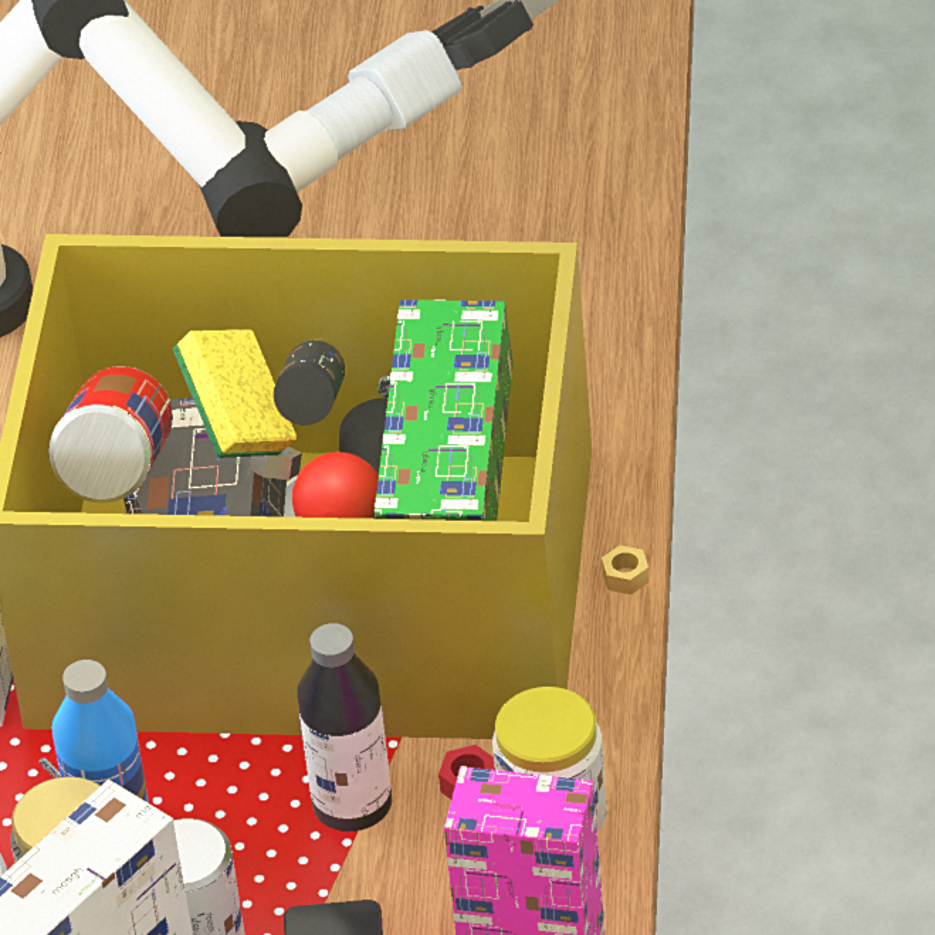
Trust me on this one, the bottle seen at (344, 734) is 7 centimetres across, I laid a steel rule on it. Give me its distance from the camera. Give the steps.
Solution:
True span ≈ 7.0 cm, as given
Endpoints: (302, 732), (382, 722)
Span in pixels = √((382 - 302)² + (732 - 722)²) = 81 px
Focal length ≈ 5180 px
Distance = focal length · true span / span in pixels = 5180 · 7.0 / 81 = 447.7 cm
